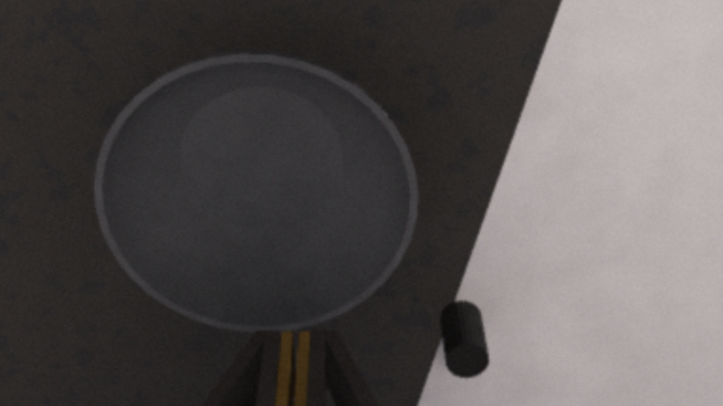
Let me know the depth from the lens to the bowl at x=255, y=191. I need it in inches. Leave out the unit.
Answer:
18.4
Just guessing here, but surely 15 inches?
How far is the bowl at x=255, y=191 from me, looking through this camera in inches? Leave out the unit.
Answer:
18.4
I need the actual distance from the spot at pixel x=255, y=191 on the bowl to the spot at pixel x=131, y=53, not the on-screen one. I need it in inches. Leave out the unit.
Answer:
3
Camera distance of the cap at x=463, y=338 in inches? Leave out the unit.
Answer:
18.9
